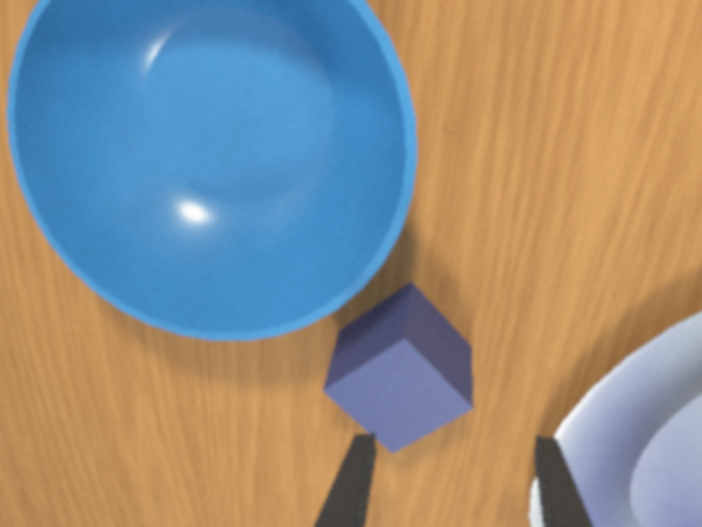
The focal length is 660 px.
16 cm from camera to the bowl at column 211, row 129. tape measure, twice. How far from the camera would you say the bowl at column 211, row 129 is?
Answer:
16 cm.
